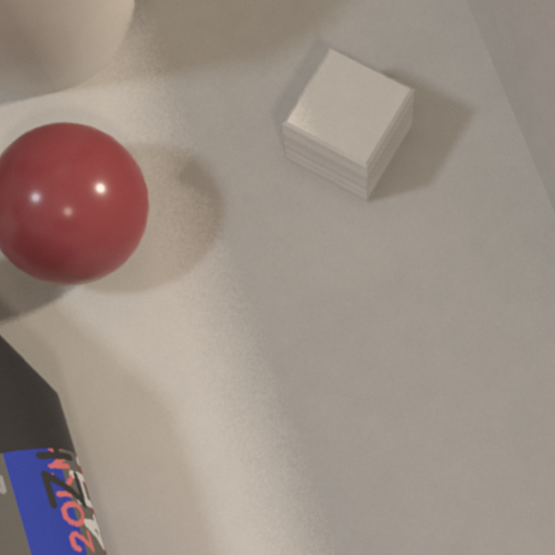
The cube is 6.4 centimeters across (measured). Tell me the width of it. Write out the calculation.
Actual size = 6.4 cm (your figure)
No estimate is needed, so the answer is 6.4 cm.
